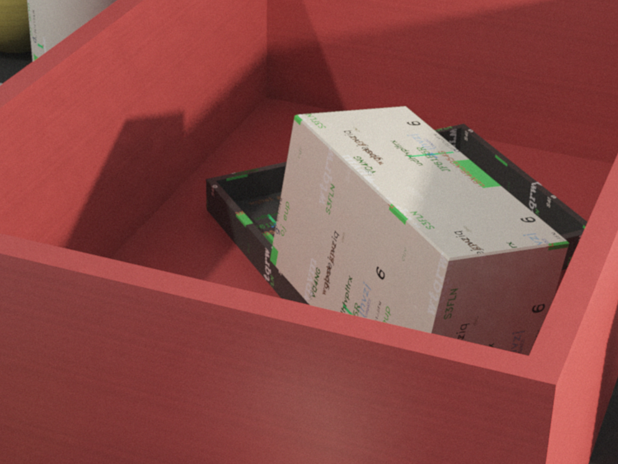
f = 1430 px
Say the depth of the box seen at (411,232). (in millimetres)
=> 557 mm
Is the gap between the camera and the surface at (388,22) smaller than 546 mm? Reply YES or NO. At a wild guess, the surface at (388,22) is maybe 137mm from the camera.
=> NO
